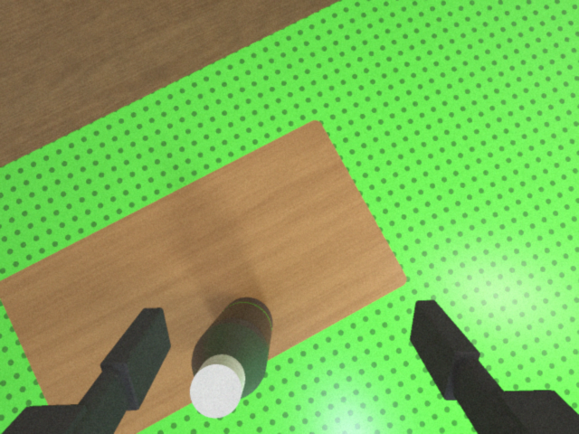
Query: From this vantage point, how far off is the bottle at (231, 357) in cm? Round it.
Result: 17 centimeters.
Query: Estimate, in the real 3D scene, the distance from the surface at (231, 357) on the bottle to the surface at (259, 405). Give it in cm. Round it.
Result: 14 centimeters.
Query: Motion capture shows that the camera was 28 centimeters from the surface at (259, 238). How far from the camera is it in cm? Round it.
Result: 28 centimeters.
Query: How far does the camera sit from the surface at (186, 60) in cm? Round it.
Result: 93 centimeters.
